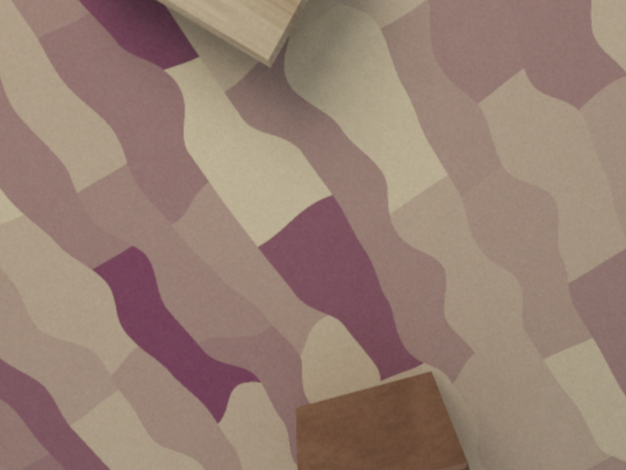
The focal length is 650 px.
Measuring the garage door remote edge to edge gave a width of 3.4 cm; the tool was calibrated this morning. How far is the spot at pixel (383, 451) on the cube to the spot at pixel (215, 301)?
Approximately 5.1 cm.
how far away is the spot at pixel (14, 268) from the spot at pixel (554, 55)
Approximately 12.8 cm.
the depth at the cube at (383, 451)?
Approximately 13.9 cm.
